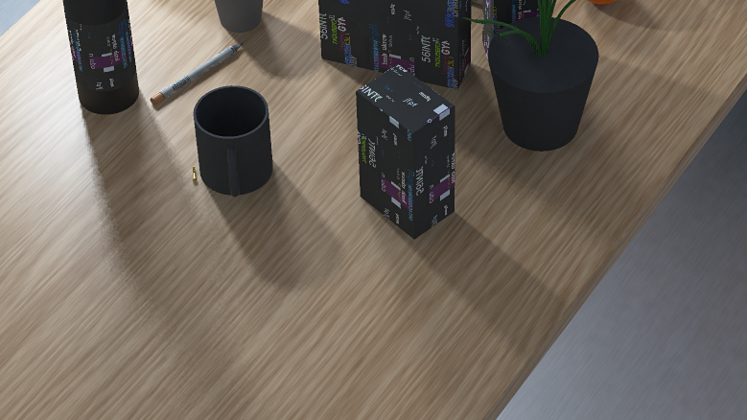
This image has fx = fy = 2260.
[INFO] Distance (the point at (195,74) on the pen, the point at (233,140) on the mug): 0.22 m
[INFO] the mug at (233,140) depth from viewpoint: 2.63 m
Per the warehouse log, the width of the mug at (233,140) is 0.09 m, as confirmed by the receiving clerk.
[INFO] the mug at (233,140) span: 0.14 m
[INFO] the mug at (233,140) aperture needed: 0.09 m
